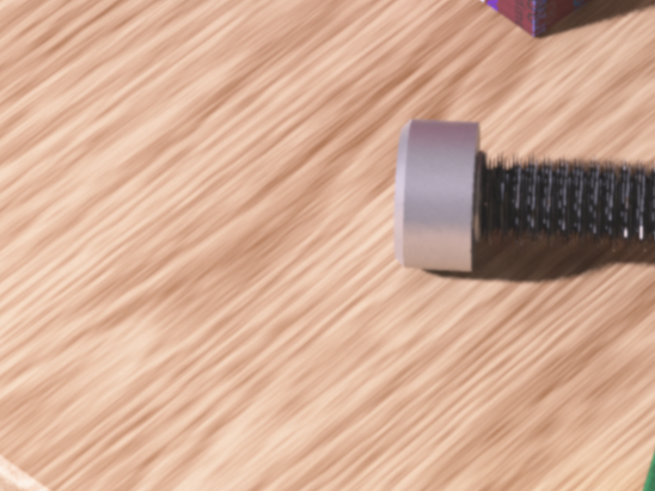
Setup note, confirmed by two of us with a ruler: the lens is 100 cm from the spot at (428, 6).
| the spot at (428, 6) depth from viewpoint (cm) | 100 |
